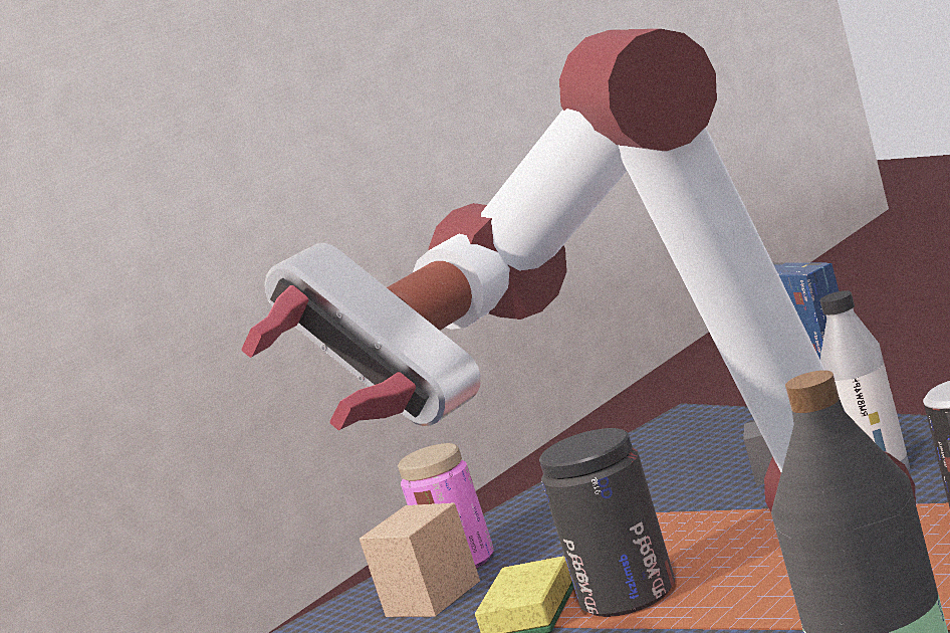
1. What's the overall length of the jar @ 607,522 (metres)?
about 0.17 metres
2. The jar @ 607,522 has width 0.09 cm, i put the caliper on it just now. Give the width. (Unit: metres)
That 0.09 cm doesn't fit this picture. I'd estimate 0.09 metres.
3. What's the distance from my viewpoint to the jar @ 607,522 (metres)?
about 1.79 metres
